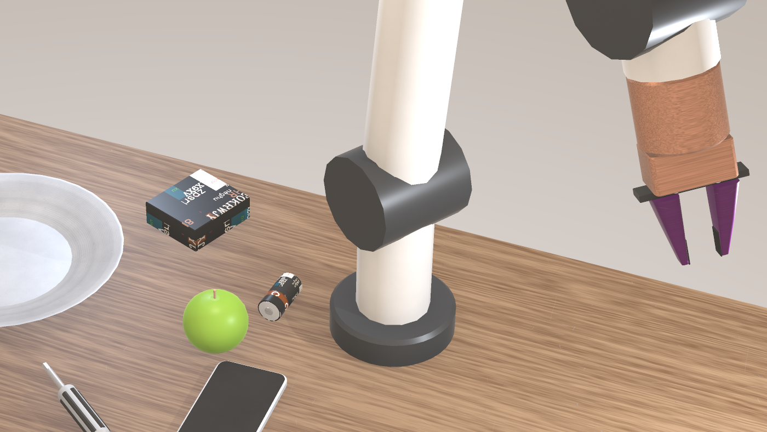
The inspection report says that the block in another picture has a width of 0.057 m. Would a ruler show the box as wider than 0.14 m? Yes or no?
No
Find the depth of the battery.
The depth of the battery is 2.03 m.
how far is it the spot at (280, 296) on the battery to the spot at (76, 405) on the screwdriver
The Euclidean distance from the spot at (280, 296) on the battery to the spot at (76, 405) on the screwdriver measures 0.25 m.
